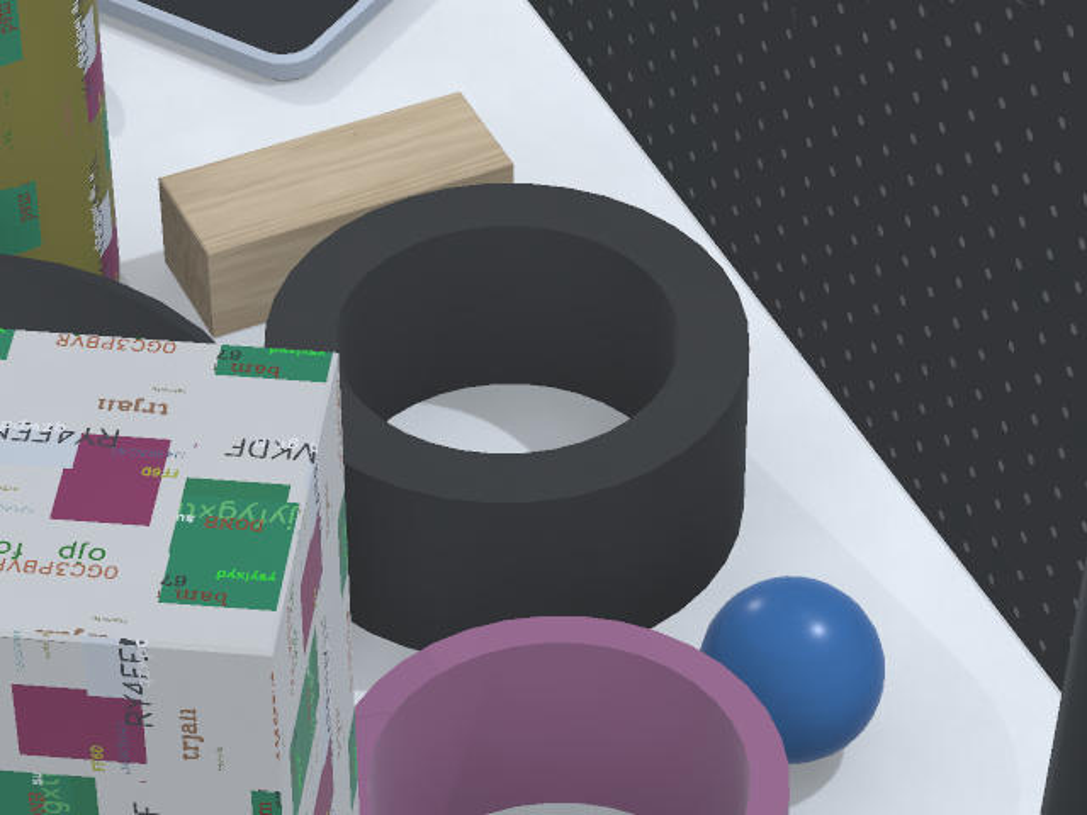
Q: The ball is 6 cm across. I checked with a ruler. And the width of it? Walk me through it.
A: True size ≈ 6.0 cm (given)
No estimate is needed, so the answer is 6.0 cm.
